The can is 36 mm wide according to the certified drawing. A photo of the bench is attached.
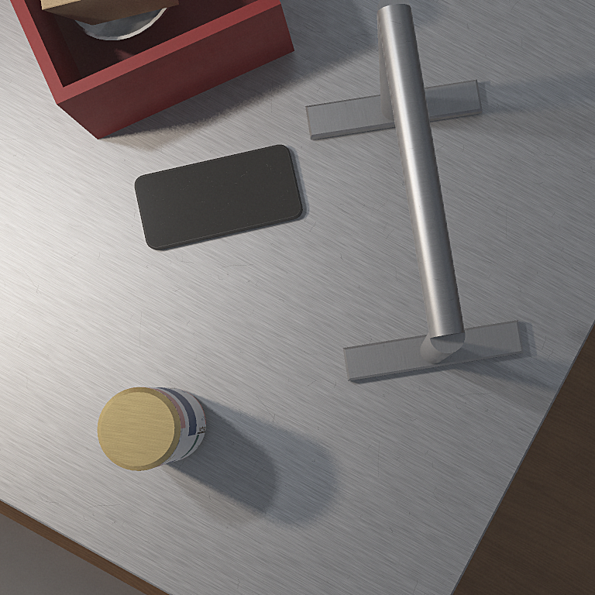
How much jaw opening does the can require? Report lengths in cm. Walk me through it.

Real size ≈ 3.6 cm (from the question)
Answer: 3.6 cm
